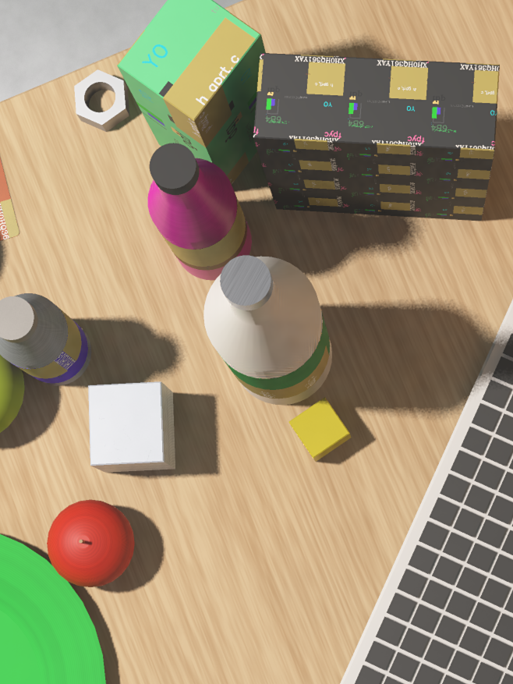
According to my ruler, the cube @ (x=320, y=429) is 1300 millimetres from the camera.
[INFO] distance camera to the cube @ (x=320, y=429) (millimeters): 1300
